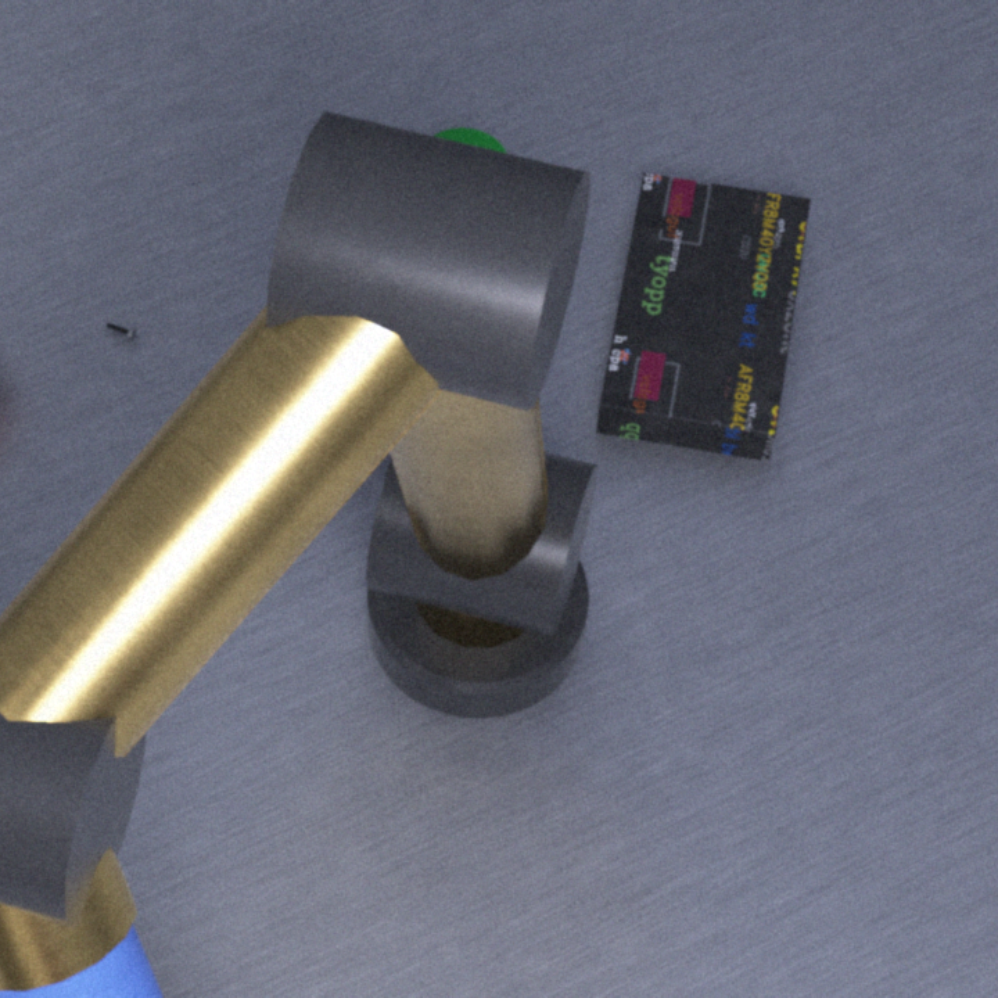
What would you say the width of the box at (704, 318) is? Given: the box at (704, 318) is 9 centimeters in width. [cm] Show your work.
True size = 9.0 cm (as stated)
Answer: 9.0 cm
